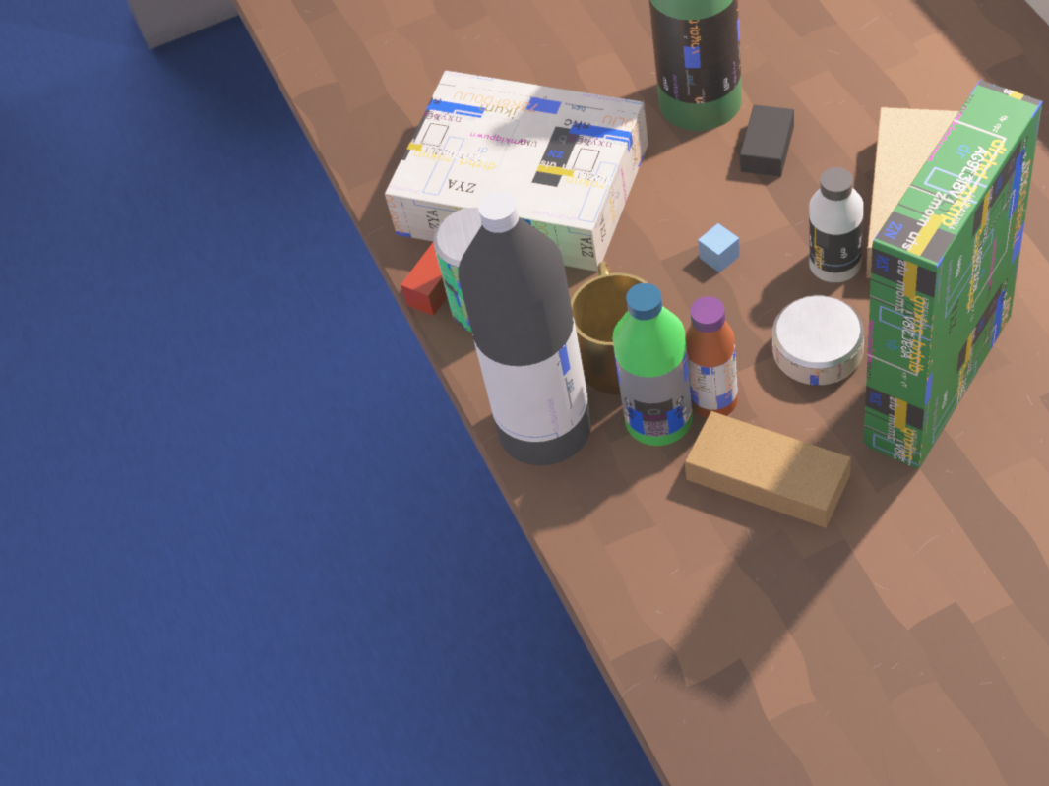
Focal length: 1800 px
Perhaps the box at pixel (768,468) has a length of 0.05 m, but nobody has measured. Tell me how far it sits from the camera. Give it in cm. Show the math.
True span ≈ 14.0 cm
Endpoints: (693, 444), (841, 493)
Span in the image = sqrt((841 - 693)^2 + (493 - 444)^2) = 156 px
Depth = focal length * true span / span in the image = 1800 * 14.0 / 156 = 161.5 cm
